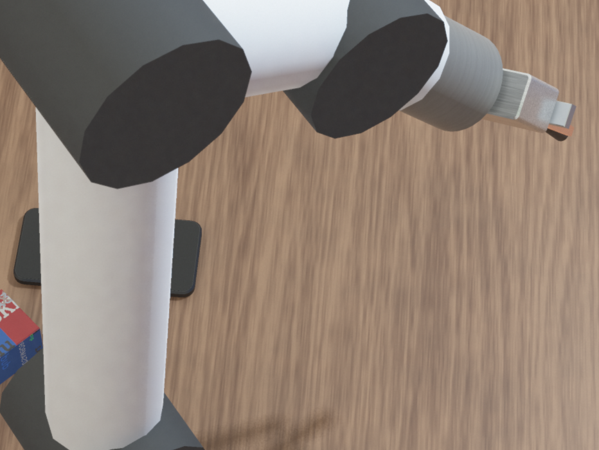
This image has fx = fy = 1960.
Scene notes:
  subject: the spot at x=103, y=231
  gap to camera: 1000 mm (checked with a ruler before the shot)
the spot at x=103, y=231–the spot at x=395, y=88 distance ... 214 mm.
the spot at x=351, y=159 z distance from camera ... 1591 mm.
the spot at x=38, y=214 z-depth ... 1544 mm.
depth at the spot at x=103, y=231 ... 1000 mm.
